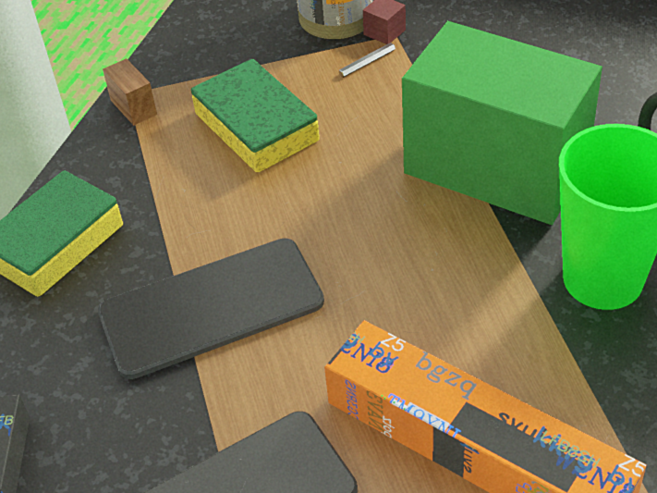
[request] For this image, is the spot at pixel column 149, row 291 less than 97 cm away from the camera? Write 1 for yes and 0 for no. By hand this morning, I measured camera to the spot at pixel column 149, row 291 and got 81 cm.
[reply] 1
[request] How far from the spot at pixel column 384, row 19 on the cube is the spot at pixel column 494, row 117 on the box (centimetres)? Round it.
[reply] 23 cm
